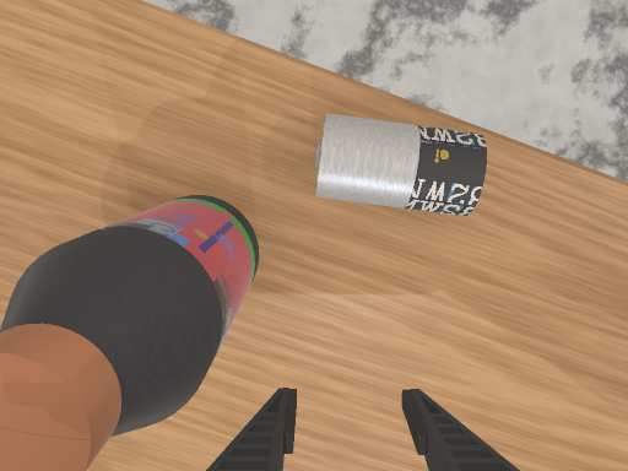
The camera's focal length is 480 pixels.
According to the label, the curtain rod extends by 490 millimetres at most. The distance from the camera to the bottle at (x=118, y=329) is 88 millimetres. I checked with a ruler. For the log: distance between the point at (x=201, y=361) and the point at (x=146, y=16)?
131 millimetres
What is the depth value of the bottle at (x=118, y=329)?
88 millimetres
